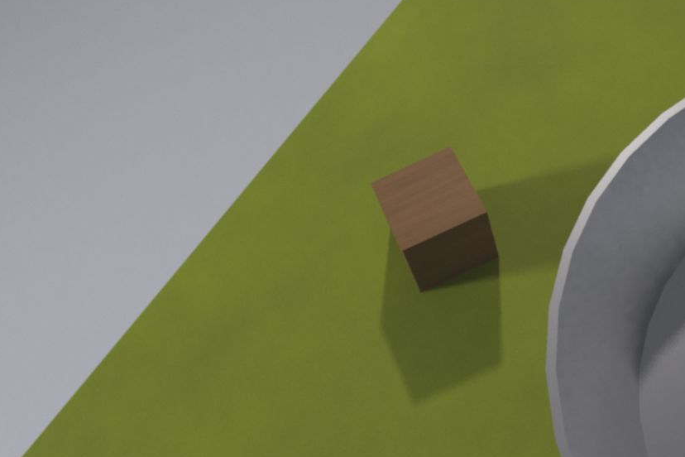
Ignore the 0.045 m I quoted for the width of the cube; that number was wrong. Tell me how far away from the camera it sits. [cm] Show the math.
Actual span ~ 3.3 cm
Edges: (395, 238), (479, 199)
Span in pixels = sqrt((479 - 395)**2 + (238 - 199)**2) = 93 px
Focal length ~ 930 px
Distance = focal length * actual span / span in pixels = 930 * 3.3 / 93 = 33.0 cm
